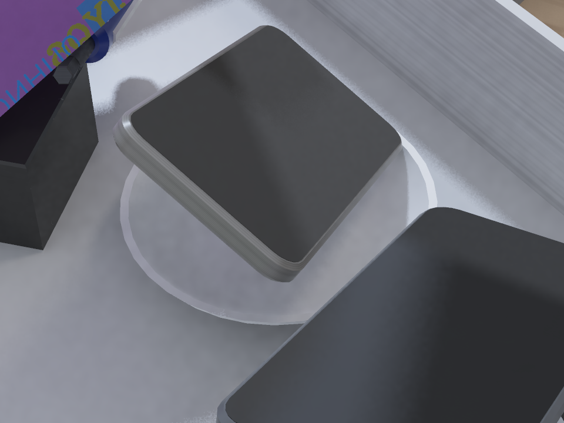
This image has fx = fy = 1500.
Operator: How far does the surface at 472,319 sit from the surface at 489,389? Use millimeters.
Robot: 37 mm
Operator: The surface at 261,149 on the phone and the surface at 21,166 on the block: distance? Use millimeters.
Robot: 98 mm
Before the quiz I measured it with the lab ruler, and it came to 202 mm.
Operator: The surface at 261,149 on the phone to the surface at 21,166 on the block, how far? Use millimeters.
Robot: 202 mm
